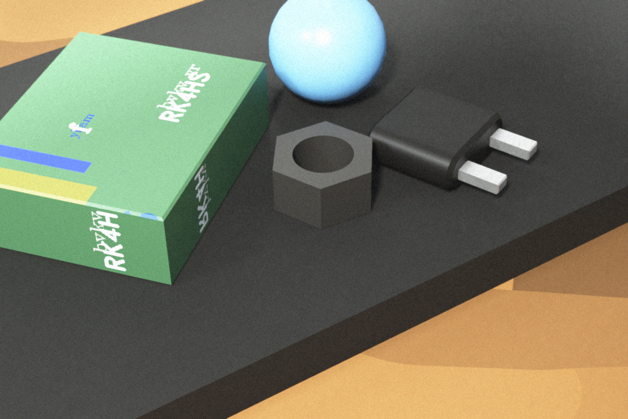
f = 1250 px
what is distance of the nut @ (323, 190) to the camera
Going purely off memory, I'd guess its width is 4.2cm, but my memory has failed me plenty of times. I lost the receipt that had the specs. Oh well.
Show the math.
True size ~ 3.2 cm
Endpoints: (272, 174), (371, 175)
Apparent size = sqrt((371 - 272)**2 + (175 - 174)**2) = 99 px
Depth = focal length * true size / apparent size = 1250 * 3.2 / 99 = 40.4 cm
